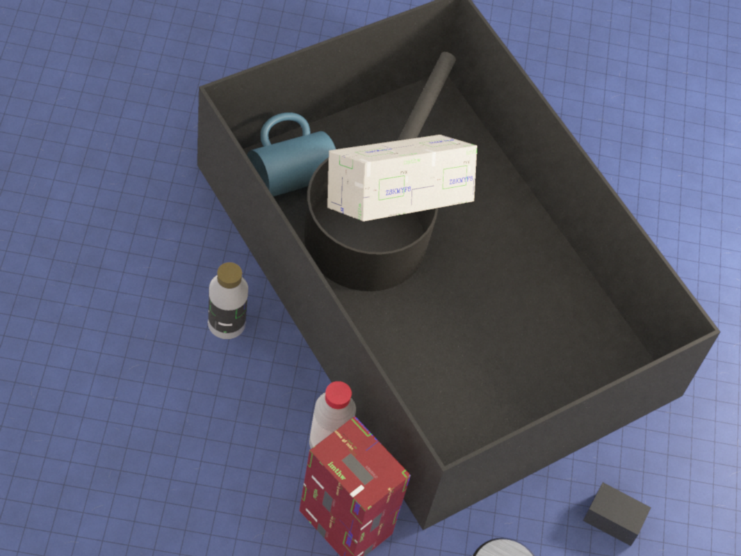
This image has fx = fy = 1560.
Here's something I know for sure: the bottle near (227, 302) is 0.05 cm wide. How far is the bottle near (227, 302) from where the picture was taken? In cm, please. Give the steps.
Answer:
0.05 cm can't be right, so I'll go by the picture.
True size ≈ 4.7 cm
Edge pixels: (208, 299), (246, 301)
Size in pixels = √((246 − 208)² + (301 − 299)²) = 38 px
Distance from the camera = focal length × true size / size in pixels = 1560 × 4.7 / 38 = 192.9 cm
